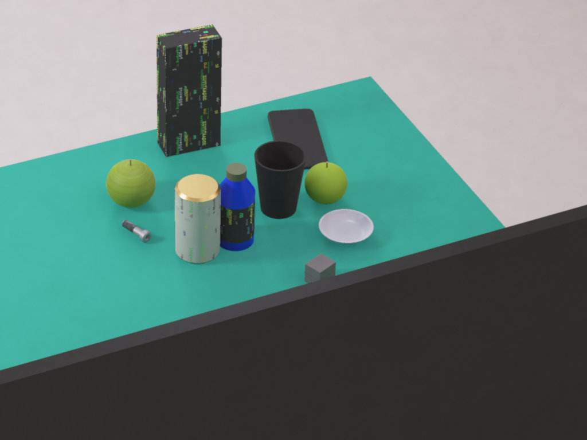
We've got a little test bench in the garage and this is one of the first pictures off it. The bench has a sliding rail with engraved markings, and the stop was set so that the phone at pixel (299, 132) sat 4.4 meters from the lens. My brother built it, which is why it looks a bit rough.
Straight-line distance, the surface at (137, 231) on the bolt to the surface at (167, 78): 0.33 meters.
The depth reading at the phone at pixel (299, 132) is 4.4 meters.
